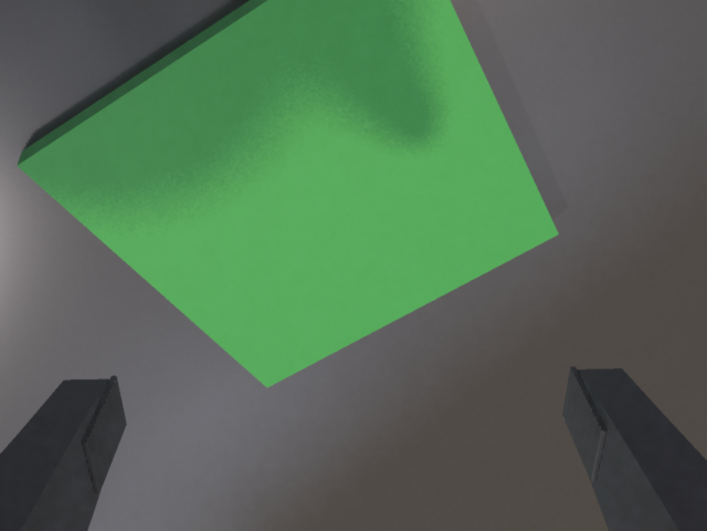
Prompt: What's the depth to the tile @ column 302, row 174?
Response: Approximately 16.3 cm.

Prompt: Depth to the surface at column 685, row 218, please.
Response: Approximately 20.3 cm.

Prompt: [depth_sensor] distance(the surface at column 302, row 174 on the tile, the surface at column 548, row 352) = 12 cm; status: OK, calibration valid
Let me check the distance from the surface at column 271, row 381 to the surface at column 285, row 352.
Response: Approximately 1.3 cm.

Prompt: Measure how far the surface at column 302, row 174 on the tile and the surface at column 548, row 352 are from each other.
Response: 12 cm.

